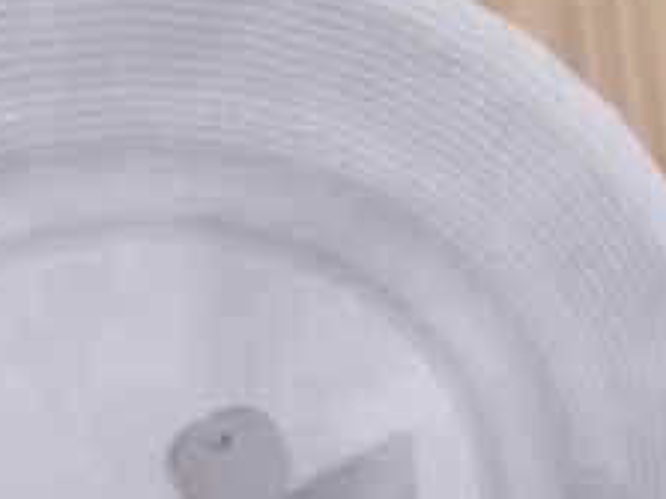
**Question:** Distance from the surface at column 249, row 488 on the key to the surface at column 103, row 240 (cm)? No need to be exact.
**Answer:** about 5 centimetres

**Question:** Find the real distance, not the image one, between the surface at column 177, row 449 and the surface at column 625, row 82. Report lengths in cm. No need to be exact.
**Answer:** about 10 centimetres

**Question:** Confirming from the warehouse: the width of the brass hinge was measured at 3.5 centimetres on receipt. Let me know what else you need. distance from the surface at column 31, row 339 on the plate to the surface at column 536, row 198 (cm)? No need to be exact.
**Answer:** about 8 centimetres

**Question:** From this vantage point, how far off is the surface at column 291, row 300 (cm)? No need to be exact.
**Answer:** about 13 centimetres

